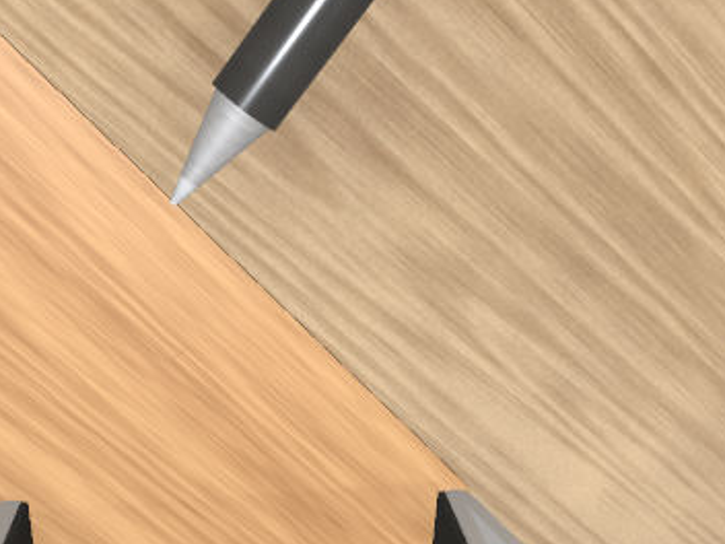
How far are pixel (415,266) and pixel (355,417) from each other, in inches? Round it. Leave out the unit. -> 1
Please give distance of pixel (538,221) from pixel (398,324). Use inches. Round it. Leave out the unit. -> 1
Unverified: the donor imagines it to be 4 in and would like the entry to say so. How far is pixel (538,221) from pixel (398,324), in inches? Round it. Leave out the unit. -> 1
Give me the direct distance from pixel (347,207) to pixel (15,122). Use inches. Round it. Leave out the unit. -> 2
